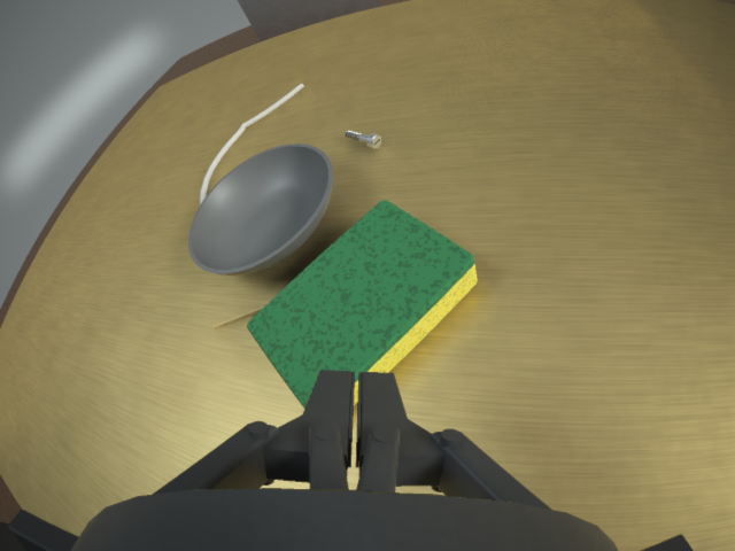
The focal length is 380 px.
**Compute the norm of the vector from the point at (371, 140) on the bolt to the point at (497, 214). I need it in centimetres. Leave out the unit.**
11.9

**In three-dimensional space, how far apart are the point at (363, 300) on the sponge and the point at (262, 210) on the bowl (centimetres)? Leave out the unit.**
14.3

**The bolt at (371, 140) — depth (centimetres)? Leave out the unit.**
27.8

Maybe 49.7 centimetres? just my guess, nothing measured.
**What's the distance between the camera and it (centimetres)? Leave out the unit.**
27.8

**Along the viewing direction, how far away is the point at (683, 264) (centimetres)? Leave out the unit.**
15.7

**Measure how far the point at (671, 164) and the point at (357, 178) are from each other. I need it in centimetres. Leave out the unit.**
22.9

